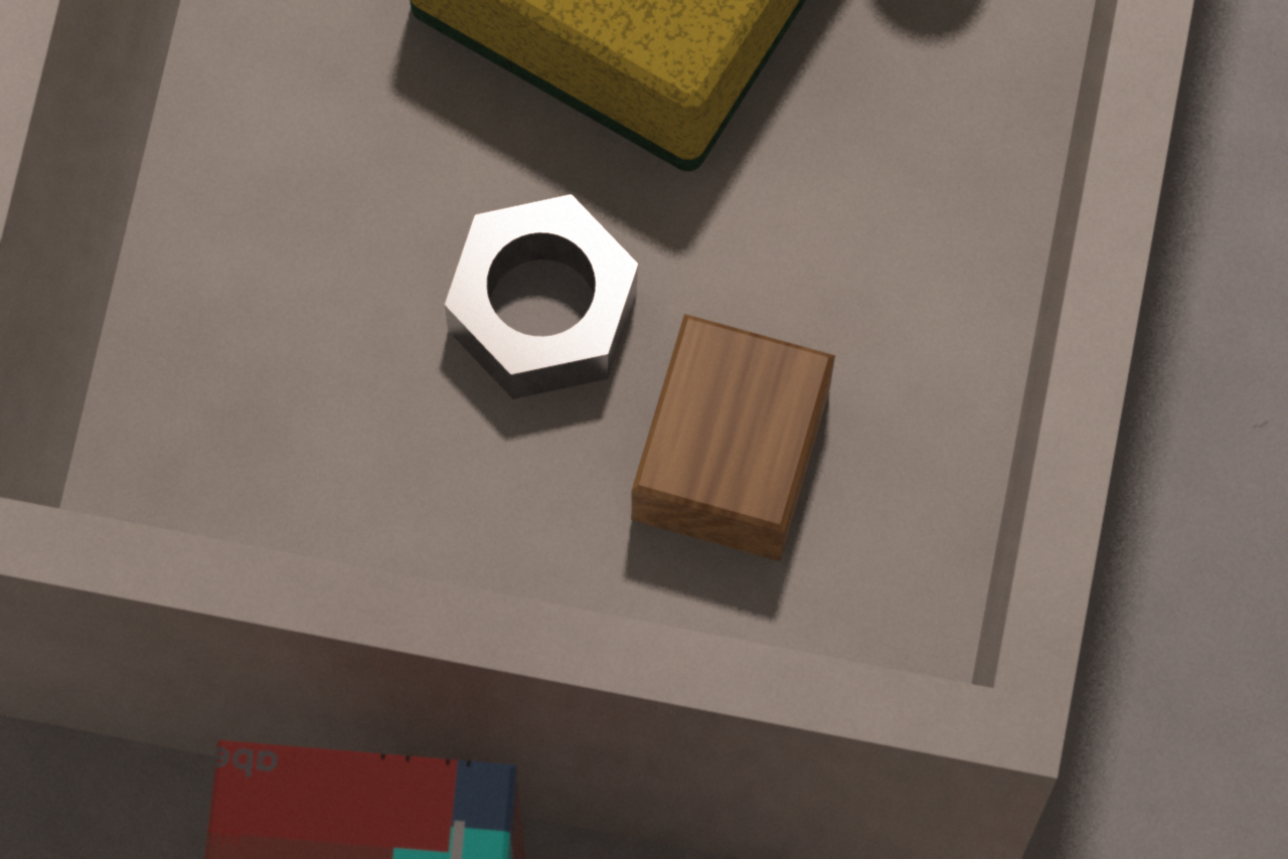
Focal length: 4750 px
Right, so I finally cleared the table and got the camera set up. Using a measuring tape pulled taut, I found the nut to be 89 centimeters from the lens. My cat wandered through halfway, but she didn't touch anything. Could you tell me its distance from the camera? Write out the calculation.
Depth = 89.0 cm (given)
No estimate is needed, so the answer is 89.0 cm.
